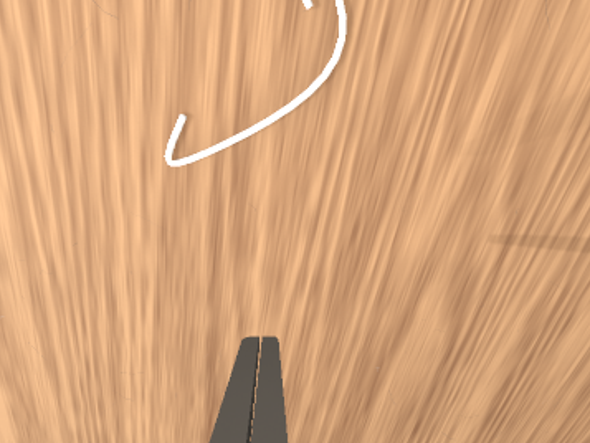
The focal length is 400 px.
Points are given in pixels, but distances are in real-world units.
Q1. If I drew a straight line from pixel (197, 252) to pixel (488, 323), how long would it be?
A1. 17 cm

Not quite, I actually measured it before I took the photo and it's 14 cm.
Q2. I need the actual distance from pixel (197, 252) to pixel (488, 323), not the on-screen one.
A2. 14 cm

